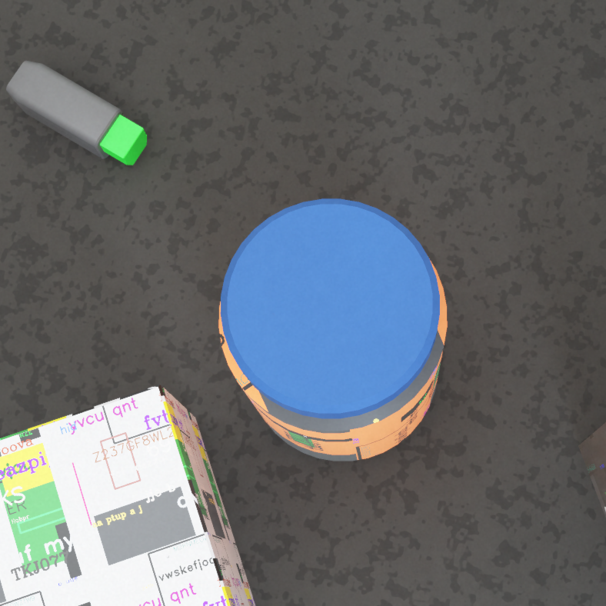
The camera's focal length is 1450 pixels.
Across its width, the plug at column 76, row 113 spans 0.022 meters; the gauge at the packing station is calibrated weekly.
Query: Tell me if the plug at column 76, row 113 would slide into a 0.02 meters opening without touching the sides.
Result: no
